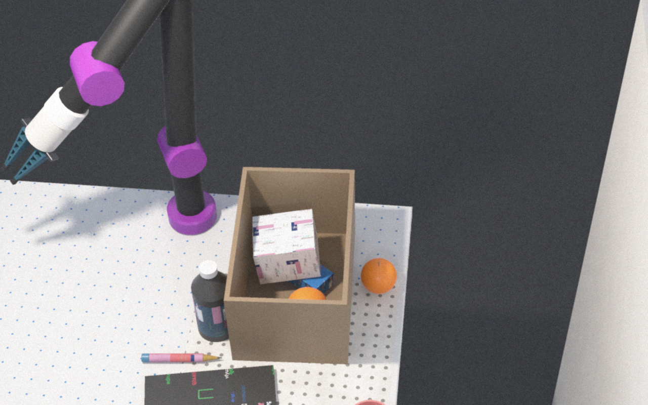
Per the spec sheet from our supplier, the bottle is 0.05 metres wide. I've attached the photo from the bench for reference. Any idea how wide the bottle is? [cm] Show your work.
Real size ≈ 5.0 cm, as given
So the width is 5.0 cm.
